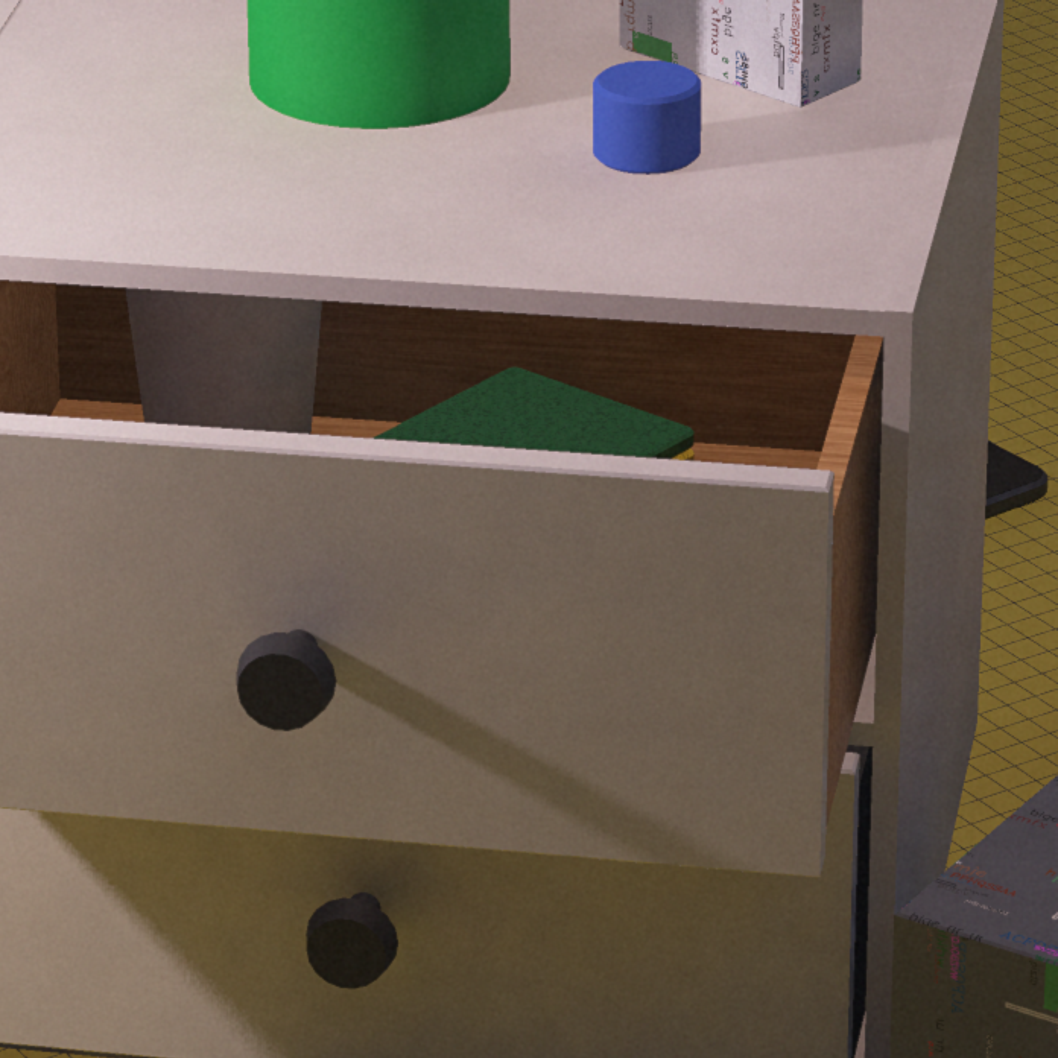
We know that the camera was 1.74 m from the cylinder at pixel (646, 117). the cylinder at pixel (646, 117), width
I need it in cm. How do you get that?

Distance = 174.0 cm (your figure)
Edge pixels: (593, 117), (700, 117)
Apparent size = 700 - 593 = 107 px
Focal length ≈ 5910 px
Real size = distance × apparent size / focal length = 174.0 × 107 / 5910 = 3.2 cm
